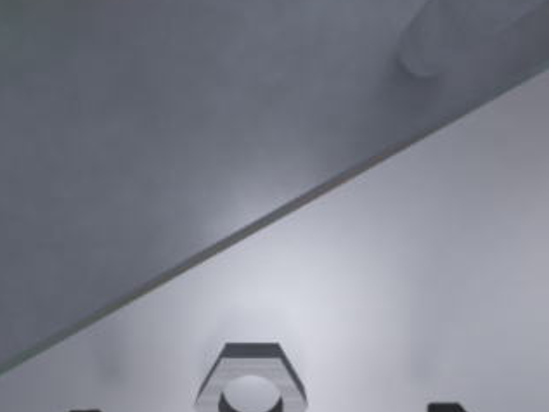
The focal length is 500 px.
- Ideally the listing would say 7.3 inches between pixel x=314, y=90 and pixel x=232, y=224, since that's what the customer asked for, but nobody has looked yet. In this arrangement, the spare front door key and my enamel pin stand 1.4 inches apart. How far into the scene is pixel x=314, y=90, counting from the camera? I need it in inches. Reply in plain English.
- 30.6 inches, roughly.
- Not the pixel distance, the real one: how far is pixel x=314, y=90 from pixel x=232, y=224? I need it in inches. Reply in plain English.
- Looks like 9.5 inches.
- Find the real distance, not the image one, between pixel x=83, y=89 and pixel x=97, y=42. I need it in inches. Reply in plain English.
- Looks like 2.9 inches.
